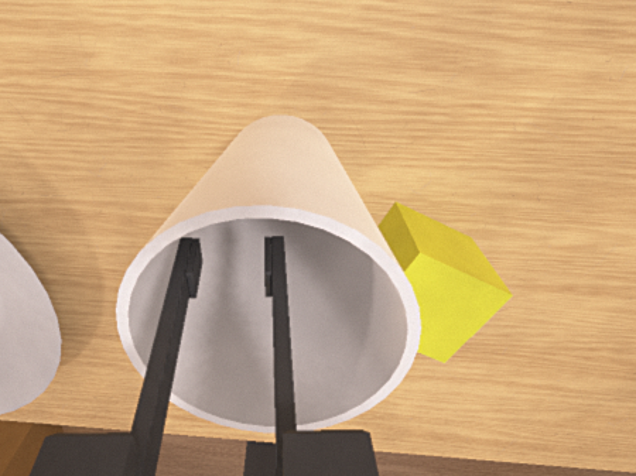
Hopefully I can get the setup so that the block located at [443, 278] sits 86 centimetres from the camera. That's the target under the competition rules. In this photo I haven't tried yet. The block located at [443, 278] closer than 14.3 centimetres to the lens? no
